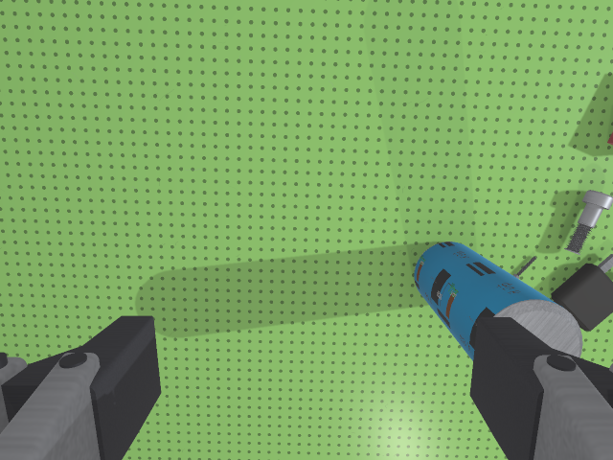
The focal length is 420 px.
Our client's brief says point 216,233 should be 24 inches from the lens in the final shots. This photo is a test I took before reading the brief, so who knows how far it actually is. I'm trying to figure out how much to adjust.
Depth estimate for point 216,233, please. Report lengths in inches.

It's roughly 13.1 inches from the lens.

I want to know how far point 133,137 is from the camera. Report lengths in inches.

About 12.5 inches from the camera.

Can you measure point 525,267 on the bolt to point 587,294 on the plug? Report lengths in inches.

Approximately 2 inches.

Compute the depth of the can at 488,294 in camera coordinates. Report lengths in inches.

Approximately 8.9 inches.

